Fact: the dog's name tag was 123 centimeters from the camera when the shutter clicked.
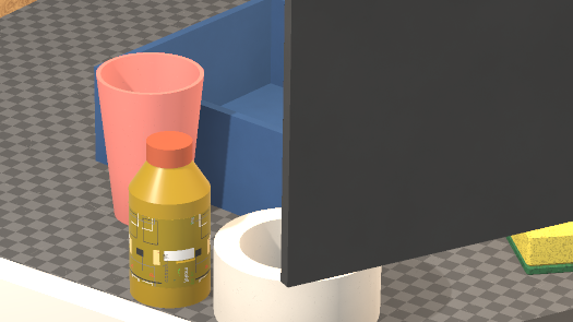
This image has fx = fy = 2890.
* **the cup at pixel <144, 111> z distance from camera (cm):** 195
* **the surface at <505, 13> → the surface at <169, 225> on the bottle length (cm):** 32
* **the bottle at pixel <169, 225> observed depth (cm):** 186
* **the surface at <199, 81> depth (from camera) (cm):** 196
